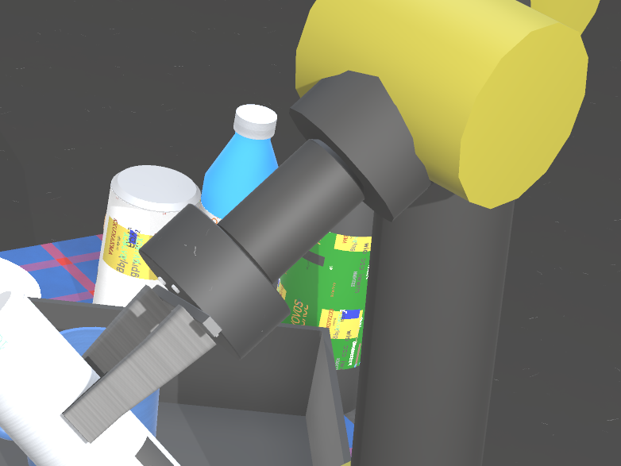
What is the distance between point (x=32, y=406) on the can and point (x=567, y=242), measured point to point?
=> approx. 295cm
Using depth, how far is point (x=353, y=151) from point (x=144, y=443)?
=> approx. 18cm
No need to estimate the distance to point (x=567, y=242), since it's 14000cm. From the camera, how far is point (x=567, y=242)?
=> 14000cm can't be right. It looks like about 442cm.
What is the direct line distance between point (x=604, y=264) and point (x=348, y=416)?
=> approx. 218cm
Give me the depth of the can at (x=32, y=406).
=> approx. 151cm
